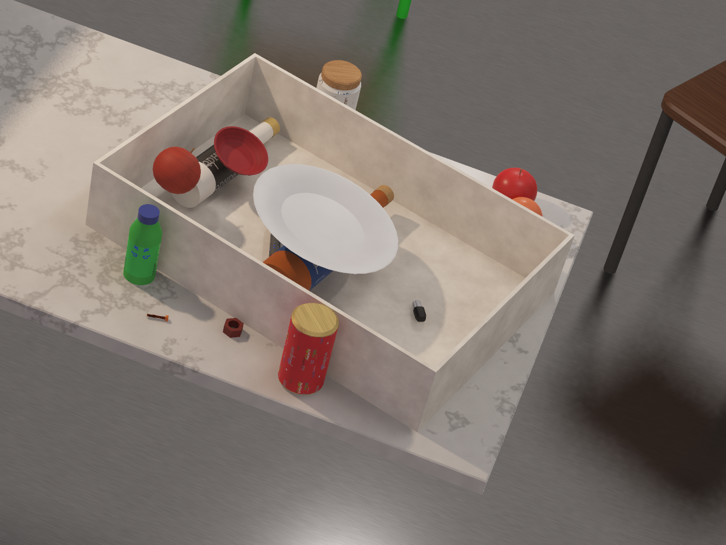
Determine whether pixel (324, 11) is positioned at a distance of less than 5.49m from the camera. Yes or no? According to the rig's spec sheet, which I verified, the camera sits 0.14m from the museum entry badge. Yes
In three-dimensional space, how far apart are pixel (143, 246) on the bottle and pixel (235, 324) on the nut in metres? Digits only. 0.17
